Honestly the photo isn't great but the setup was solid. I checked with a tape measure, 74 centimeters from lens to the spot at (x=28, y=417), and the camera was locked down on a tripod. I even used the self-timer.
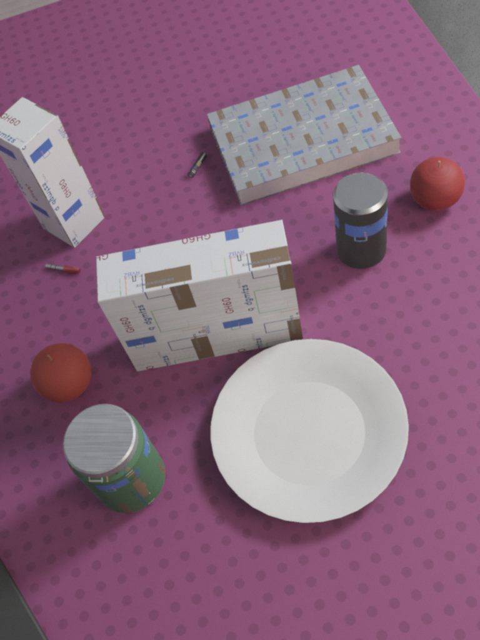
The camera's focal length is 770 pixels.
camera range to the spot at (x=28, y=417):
74 centimeters
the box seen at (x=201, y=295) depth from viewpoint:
65.4 centimeters
